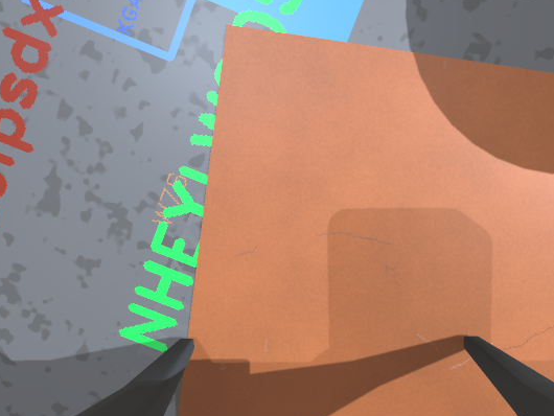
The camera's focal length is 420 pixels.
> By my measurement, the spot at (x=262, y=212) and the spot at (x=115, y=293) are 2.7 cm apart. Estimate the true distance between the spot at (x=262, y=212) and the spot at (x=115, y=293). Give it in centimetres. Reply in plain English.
It's 2.7 cm.
